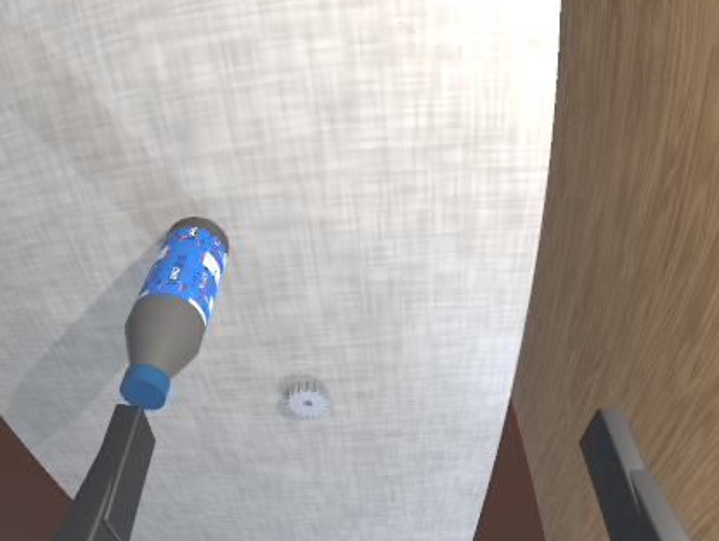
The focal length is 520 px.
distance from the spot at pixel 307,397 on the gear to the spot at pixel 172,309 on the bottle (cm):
23.8
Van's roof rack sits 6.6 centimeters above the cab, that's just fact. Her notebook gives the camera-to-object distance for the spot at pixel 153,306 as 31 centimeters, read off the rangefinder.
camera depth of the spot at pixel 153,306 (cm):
31
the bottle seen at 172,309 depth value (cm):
31.2
